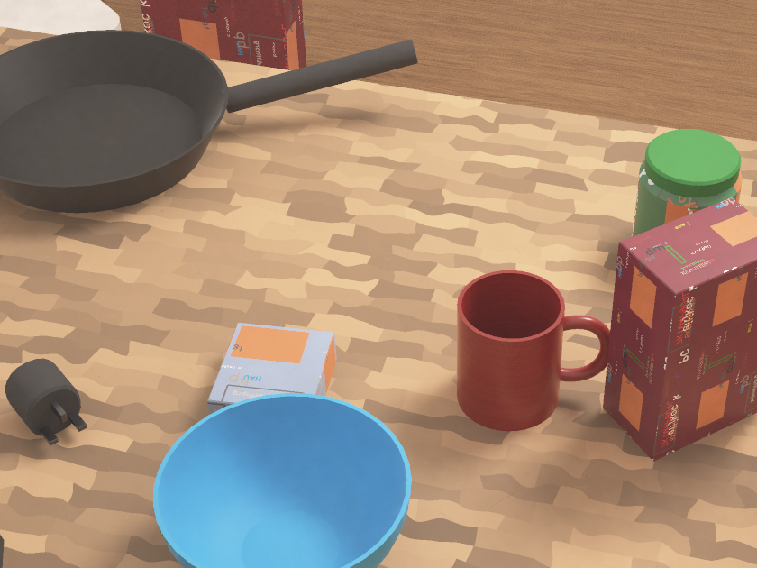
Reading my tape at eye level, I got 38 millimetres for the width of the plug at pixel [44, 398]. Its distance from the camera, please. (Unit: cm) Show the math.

Real size ≈ 3.8 cm, as given
Edges: (22, 420), (70, 383)
Apparent size = √((70 − 22)² + (420 − 383)²) = 61 px
Focal length ≈ 1490 px
Depth = focal length × real size / apparent size = 1490 × 3.8 / 61 = 92.8 cm
